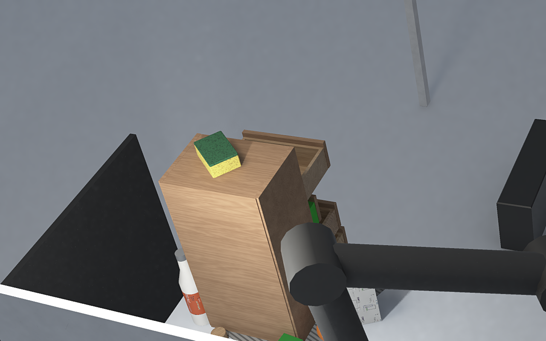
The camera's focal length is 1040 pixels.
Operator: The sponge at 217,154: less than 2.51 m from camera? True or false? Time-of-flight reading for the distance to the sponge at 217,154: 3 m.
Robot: false
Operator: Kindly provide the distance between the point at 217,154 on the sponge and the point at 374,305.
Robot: roughly 0.71 m
